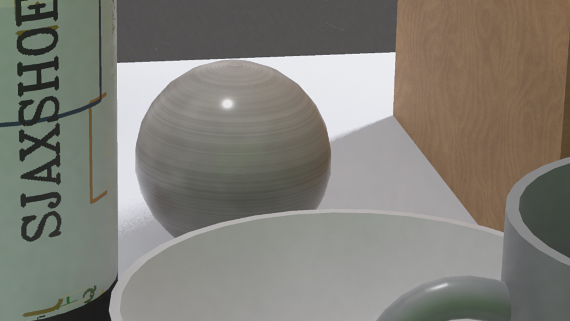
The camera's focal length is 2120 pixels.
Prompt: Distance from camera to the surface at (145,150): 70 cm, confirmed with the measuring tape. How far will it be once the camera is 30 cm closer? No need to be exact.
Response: That comes to 40 cm.

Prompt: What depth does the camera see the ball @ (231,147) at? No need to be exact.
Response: 68 cm from the camera.

